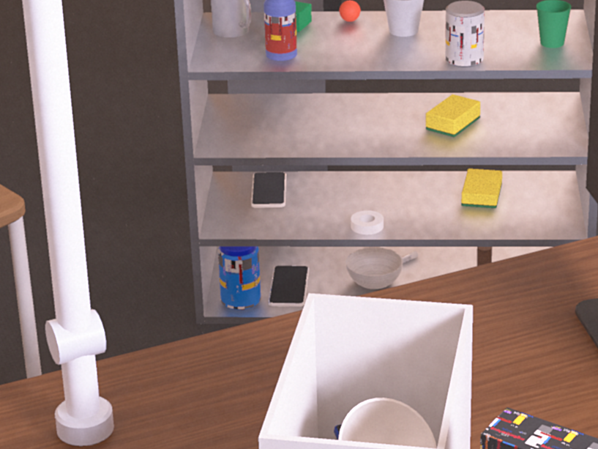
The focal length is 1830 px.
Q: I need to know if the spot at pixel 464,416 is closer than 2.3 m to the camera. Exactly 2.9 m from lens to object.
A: No
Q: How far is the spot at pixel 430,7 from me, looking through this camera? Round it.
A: About 7 m
